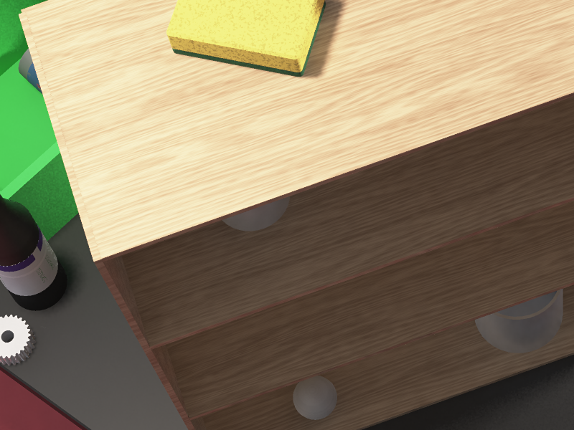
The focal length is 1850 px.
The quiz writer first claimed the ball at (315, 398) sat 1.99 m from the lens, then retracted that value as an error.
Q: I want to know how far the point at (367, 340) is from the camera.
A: About 1.64 m.
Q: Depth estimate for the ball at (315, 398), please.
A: Around 1.77 m.
